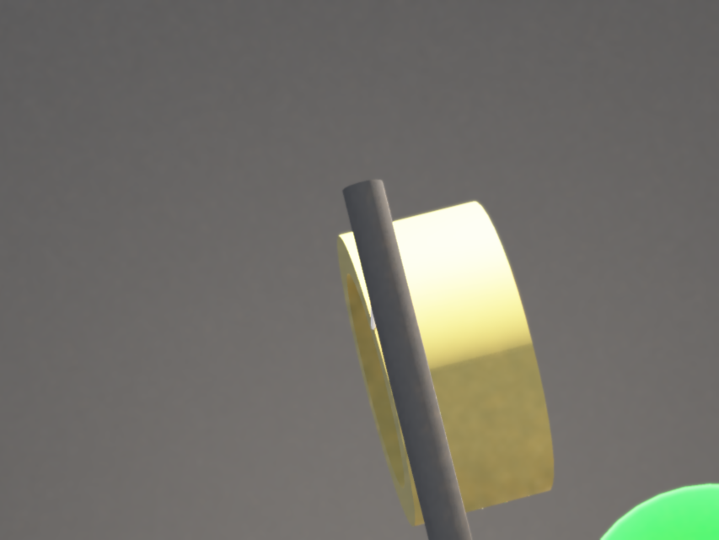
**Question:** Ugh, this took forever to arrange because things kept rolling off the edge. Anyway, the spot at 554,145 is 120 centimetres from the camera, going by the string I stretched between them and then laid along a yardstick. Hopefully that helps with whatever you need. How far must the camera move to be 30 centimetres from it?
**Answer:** 90 centimetres

